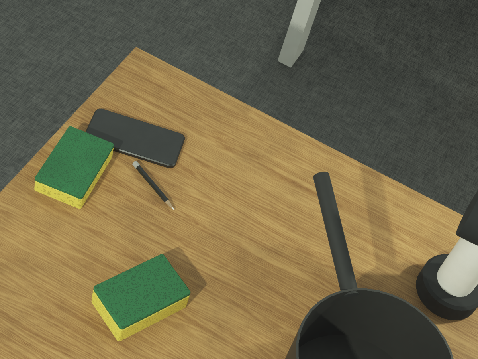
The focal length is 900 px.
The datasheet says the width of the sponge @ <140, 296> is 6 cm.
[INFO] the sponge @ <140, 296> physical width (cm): 6
